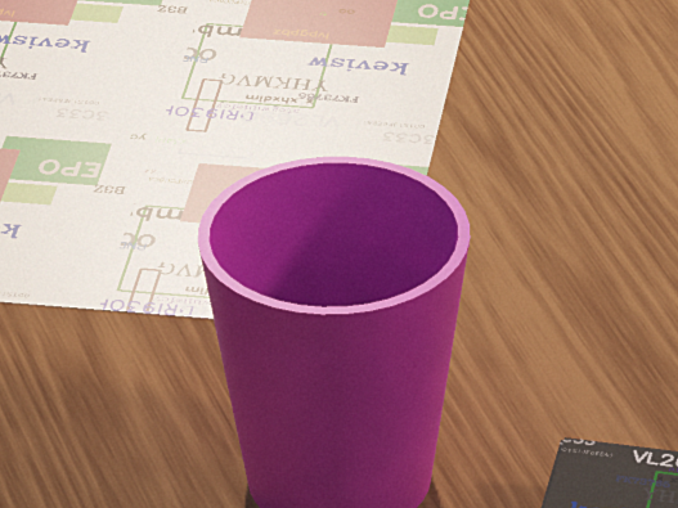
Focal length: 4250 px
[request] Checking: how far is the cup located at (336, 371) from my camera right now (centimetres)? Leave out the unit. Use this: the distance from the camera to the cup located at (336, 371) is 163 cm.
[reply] 163
